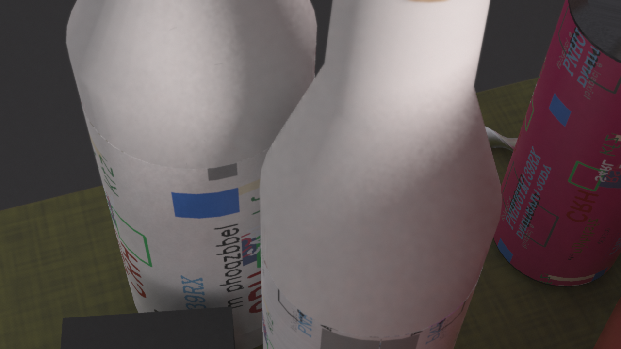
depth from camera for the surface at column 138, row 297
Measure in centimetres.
33.7 centimeters

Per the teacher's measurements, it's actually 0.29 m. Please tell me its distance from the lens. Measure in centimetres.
29 centimeters

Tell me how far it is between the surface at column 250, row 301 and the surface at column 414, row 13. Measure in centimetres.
15.4 centimeters

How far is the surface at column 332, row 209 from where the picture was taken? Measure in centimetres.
17.4 centimeters

